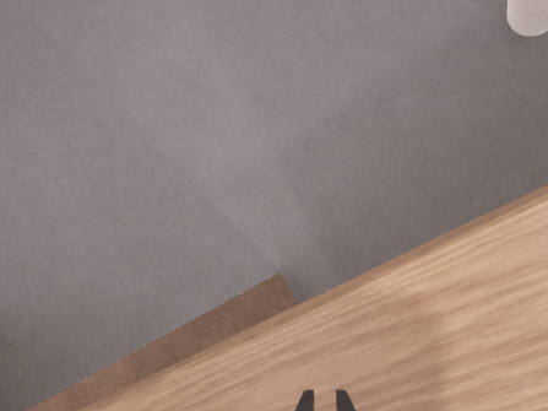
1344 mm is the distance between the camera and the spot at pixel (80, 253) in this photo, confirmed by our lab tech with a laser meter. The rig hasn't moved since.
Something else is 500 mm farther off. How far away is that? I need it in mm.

1844

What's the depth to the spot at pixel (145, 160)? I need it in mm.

1224

